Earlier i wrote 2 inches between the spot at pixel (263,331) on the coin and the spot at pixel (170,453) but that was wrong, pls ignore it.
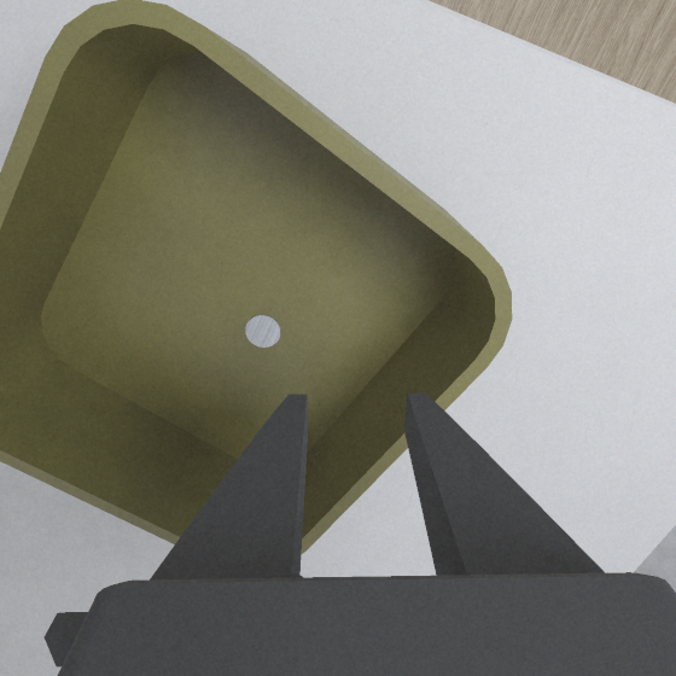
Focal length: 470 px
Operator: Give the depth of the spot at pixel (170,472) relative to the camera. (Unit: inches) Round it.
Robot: 11 inches
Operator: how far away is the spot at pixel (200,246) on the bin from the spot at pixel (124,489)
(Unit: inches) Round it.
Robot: 5 inches
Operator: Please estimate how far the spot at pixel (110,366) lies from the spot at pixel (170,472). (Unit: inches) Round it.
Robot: 3 inches
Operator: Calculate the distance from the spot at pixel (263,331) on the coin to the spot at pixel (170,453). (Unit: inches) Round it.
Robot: 4 inches
